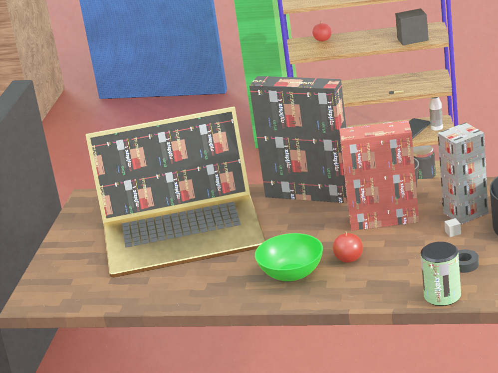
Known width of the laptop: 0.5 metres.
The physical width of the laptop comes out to 0.5 metres.
